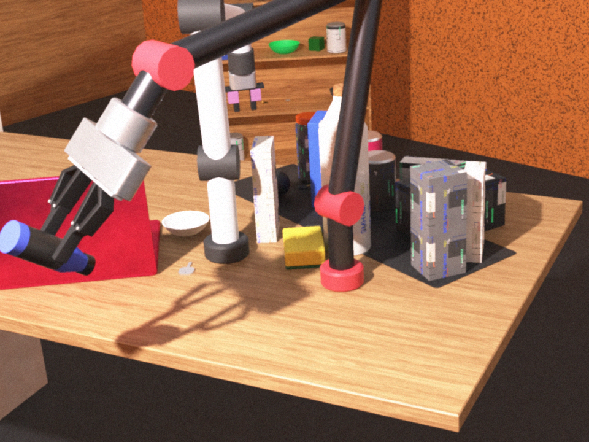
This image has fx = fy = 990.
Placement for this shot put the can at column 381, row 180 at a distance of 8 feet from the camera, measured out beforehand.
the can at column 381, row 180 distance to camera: 8 feet.
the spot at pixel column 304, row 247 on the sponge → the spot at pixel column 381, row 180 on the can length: 1 foot.
